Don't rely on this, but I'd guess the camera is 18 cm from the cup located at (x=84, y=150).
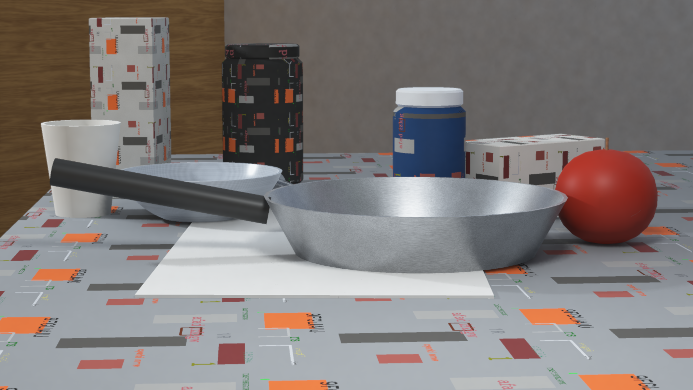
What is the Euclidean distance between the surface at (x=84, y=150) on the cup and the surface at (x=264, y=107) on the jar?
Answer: about 24.5 cm
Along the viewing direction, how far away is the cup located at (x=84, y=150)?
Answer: about 130.6 cm
